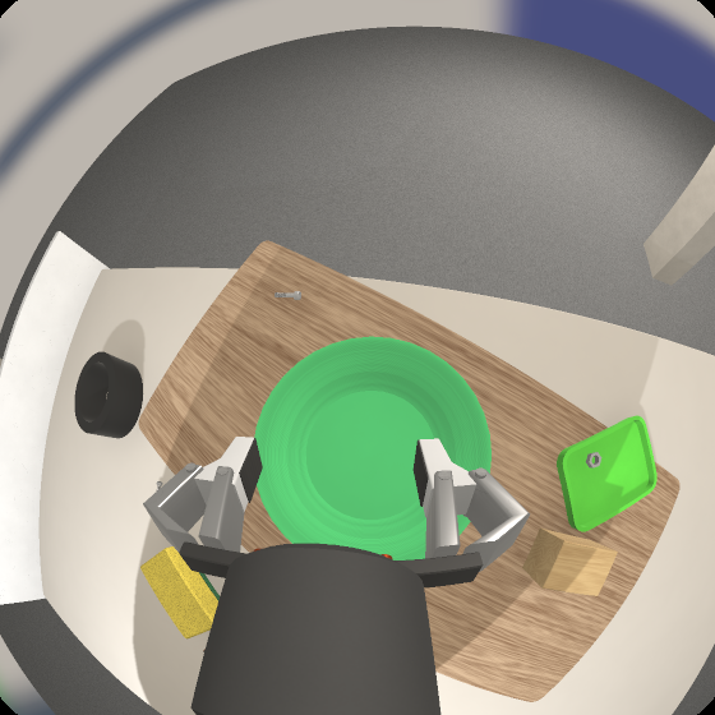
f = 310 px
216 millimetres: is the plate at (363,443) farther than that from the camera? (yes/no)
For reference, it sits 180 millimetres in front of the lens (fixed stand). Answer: no
